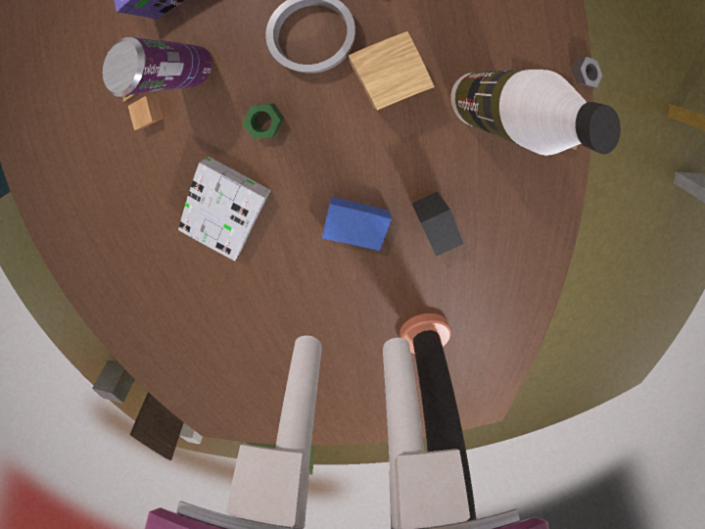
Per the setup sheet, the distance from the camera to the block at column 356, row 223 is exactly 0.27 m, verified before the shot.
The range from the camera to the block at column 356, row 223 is 0.27 m.
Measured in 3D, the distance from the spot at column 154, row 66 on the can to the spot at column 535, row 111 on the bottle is 0.23 m.
